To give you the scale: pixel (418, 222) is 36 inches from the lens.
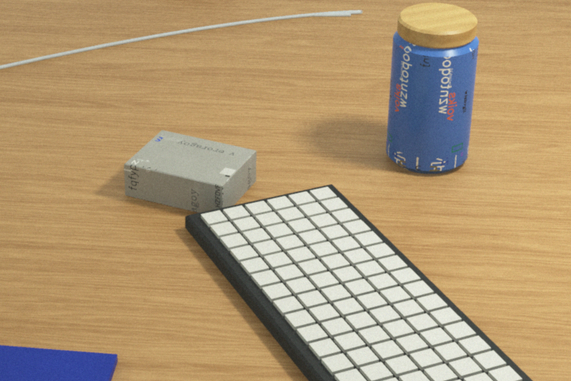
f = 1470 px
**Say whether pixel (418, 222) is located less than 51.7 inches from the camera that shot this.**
yes

